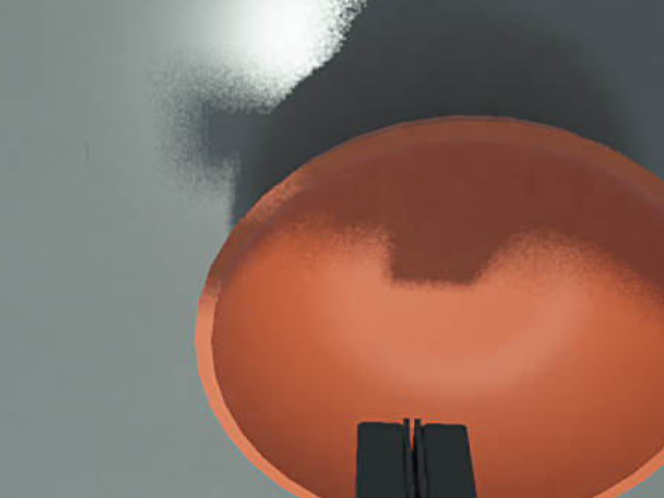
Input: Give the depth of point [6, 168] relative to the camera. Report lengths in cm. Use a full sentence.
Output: Relative to the camera, point [6, 168] sits at a depth of 15.9 centimetres.
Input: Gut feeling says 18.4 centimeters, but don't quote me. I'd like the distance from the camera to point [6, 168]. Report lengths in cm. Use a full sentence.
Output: The camera sees point [6, 168] at a depth of 15.9 centimetres.
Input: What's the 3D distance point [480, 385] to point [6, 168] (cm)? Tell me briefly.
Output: Straight-line distance, point [480, 385] to point [6, 168]: 11.4 centimetres.
